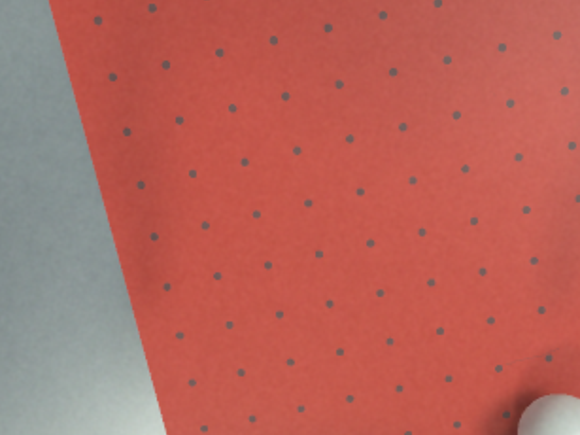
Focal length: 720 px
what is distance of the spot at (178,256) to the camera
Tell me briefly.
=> 20 cm.
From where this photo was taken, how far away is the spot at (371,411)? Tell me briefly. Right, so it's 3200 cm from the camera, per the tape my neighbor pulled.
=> That 3200 cm doesn't fit this picture. I'd estimate 21 cm.
